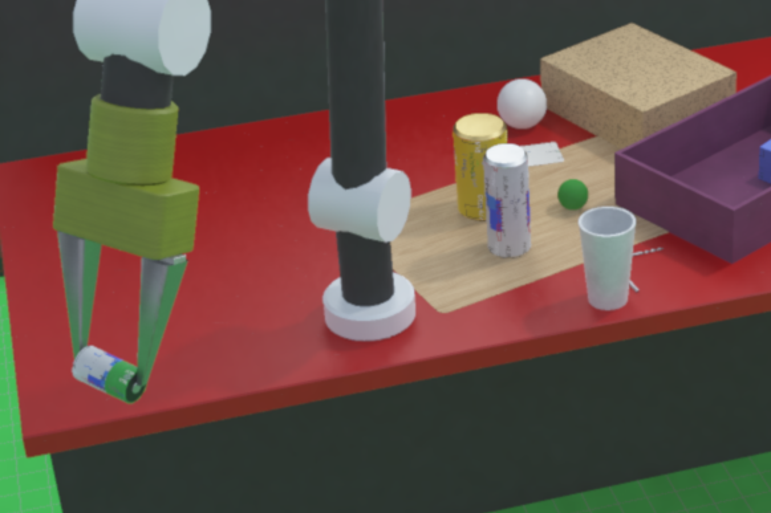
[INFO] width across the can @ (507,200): 0.05 m.
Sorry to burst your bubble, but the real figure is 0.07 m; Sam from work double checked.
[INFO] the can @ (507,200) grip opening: 0.07 m.
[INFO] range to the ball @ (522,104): 3.37 m.
